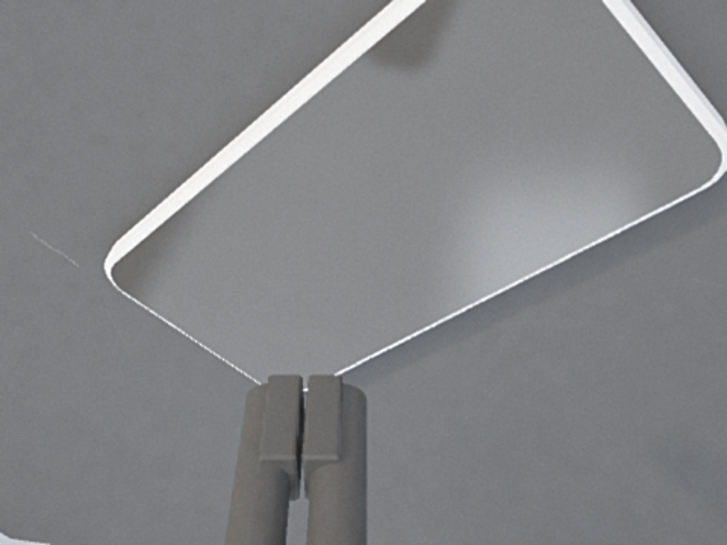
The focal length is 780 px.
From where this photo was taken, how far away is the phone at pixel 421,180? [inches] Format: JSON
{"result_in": 6.9}
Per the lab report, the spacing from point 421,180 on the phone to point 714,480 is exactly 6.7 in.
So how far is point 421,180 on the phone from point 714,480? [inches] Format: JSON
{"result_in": 6.7}
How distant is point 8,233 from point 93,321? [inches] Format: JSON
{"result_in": 1.7}
